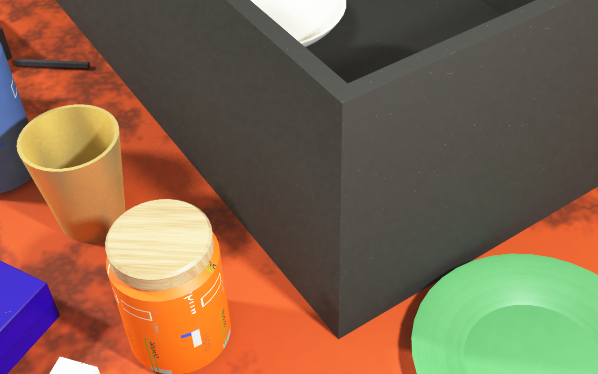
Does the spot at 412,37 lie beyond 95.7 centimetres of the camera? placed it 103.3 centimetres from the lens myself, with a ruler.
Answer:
yes
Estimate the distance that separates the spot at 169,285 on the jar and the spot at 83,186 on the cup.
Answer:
Straight line: 18.2 centimetres.
